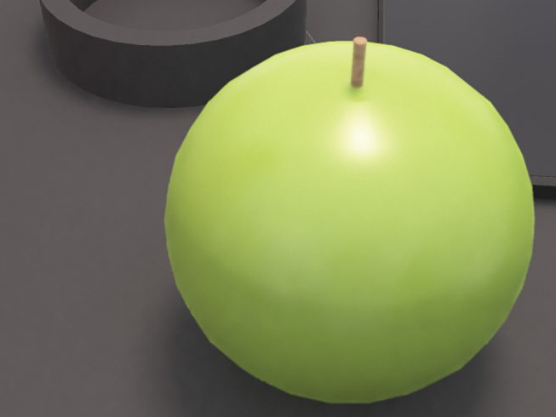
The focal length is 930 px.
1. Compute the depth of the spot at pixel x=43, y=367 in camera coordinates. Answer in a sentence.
The depth at the spot at pixel x=43, y=367 is 22.5 cm.
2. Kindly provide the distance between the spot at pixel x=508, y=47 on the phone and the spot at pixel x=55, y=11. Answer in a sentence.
The Euclidean distance from the spot at pixel x=508, y=47 on the phone to the spot at pixel x=55, y=11 measures 15 cm.
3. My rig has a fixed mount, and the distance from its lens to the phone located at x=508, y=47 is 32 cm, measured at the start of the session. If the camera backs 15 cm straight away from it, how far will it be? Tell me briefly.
That would be 47 cm.
